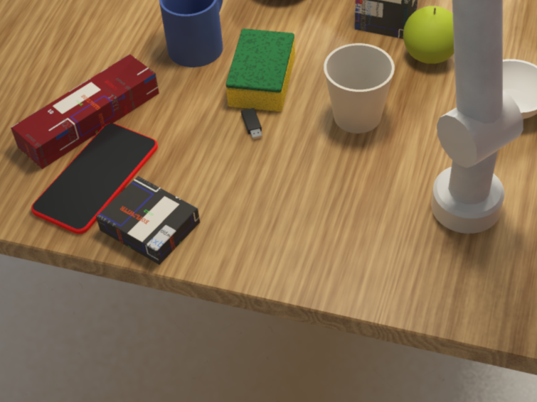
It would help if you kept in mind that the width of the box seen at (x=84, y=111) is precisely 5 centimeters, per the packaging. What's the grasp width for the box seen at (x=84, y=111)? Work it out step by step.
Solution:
Physical size = 5.0 cm (from the question)
So the width is 5.0 cm.
